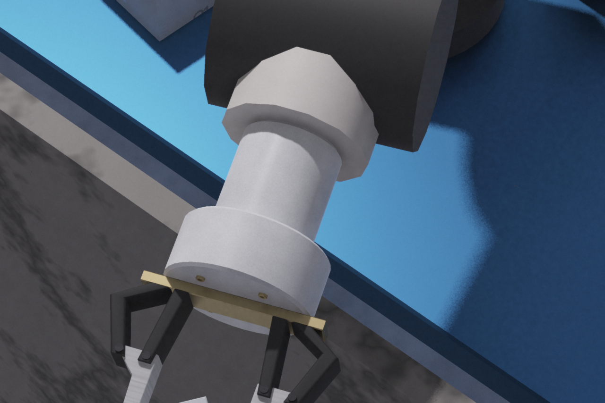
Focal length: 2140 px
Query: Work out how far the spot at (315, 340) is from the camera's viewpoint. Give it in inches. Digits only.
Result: 43
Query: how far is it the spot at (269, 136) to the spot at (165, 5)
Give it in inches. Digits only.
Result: 13.5
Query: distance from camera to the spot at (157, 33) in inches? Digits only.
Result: 57.7
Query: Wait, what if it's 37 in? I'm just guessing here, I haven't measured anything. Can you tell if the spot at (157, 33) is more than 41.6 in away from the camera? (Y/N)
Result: Y
